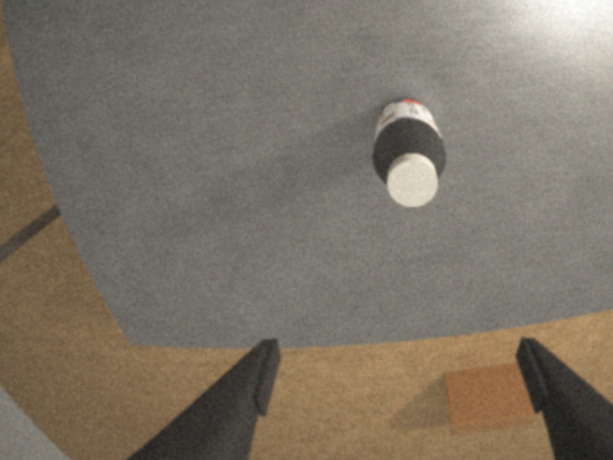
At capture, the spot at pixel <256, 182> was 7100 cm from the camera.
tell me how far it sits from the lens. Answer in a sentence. 7100 cm can't be right. It looks like about 42 cm.
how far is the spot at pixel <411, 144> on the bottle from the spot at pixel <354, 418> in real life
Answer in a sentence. It's about 191 cm.
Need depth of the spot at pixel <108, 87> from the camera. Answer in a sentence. I'd estimate 40 cm.
